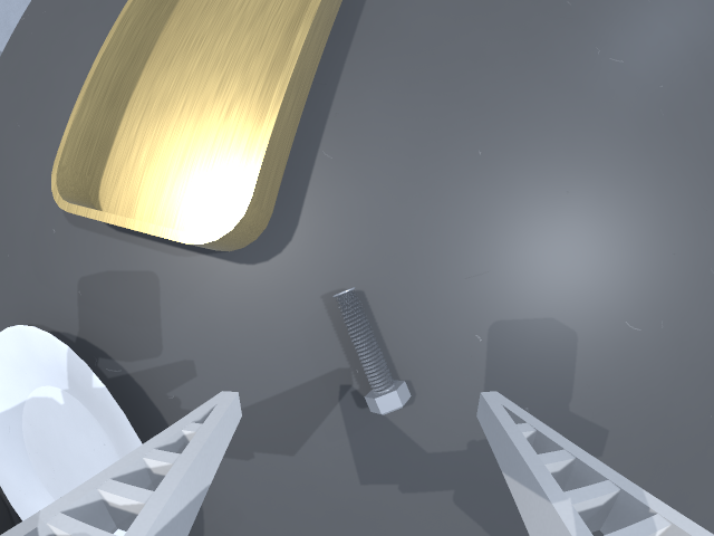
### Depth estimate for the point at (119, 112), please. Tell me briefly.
Somewhere near 15.9 centimeters.

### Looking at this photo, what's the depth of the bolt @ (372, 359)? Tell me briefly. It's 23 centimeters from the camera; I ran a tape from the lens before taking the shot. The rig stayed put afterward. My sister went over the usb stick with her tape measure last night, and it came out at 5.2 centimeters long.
23 centimeters from the camera.

